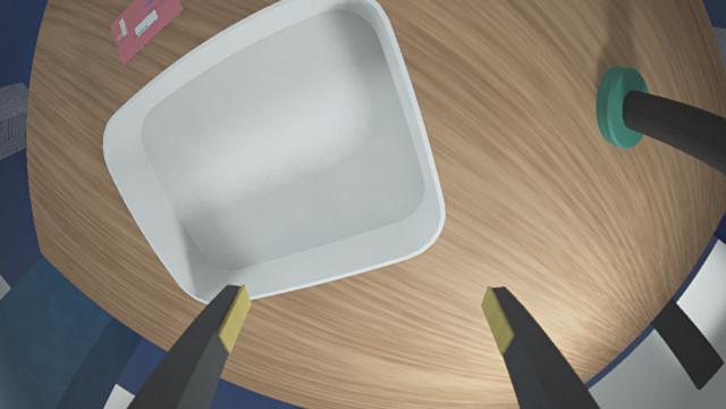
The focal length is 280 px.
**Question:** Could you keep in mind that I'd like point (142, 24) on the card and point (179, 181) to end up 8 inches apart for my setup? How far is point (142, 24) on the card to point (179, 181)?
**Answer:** 6.3 inches

